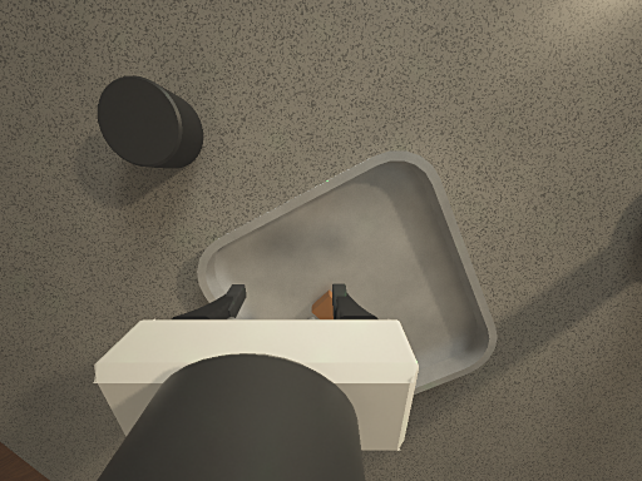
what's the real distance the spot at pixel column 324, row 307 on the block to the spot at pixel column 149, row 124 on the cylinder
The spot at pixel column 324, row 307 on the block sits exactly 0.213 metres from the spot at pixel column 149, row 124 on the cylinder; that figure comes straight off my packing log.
0.213 metres.

